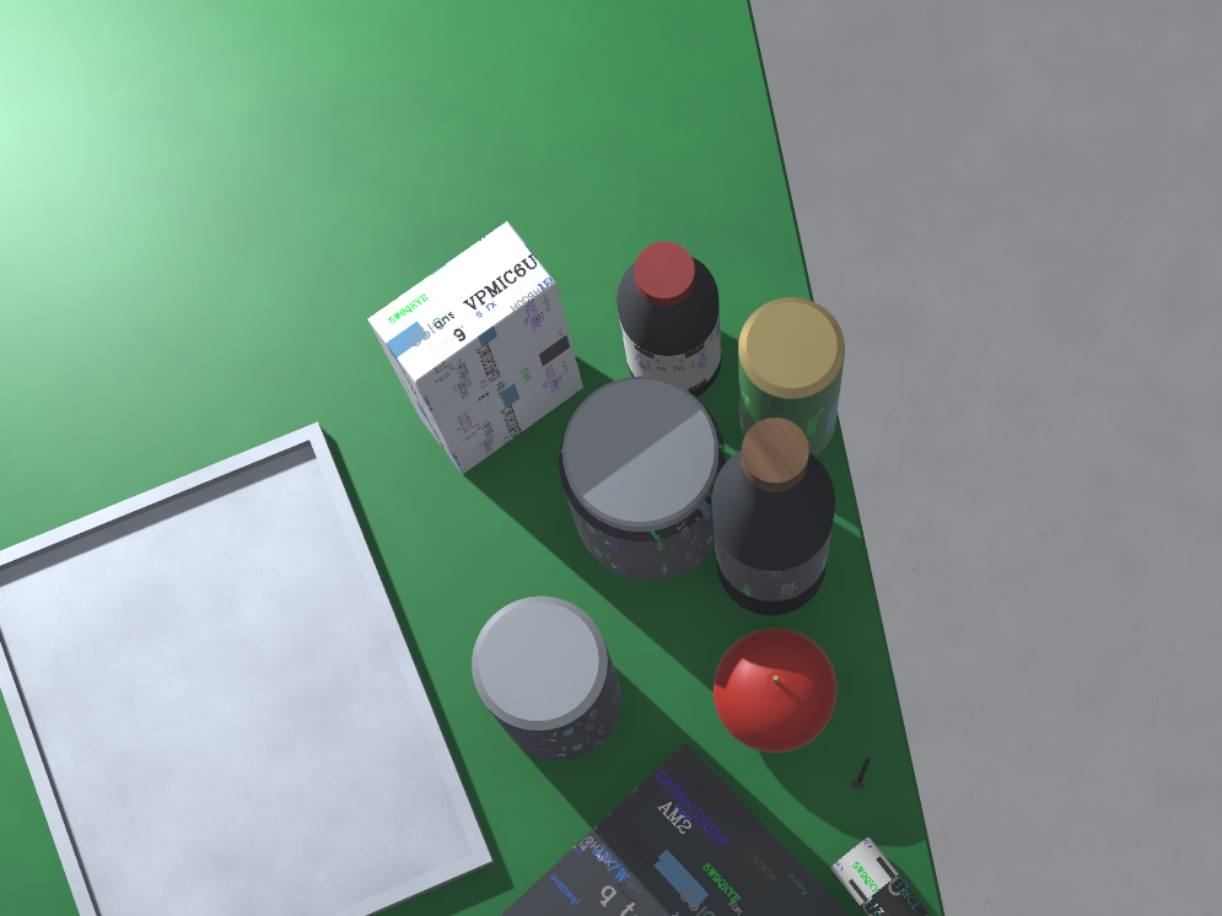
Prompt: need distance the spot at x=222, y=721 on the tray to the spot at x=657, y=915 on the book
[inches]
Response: 10.1

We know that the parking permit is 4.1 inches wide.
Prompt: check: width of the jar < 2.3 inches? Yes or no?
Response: no

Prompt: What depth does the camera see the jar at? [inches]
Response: 42.8

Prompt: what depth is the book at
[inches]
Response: 44.6

